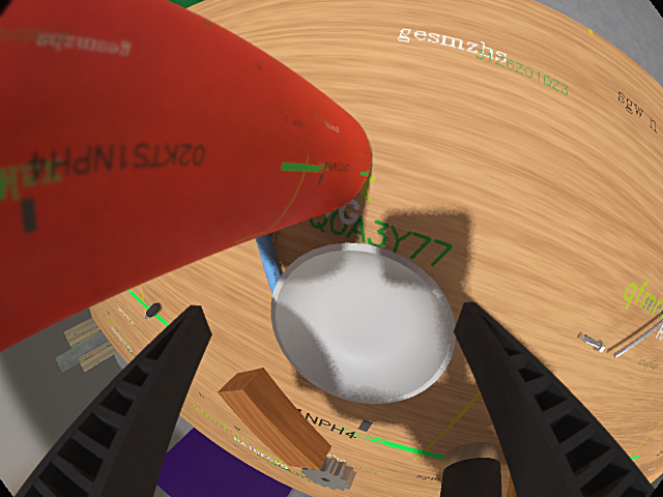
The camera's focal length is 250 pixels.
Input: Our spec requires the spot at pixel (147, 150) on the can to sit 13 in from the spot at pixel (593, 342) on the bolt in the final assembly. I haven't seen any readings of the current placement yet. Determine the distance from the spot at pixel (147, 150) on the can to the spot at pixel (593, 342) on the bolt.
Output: about 7.5 in
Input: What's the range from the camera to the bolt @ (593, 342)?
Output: about 3.2 in
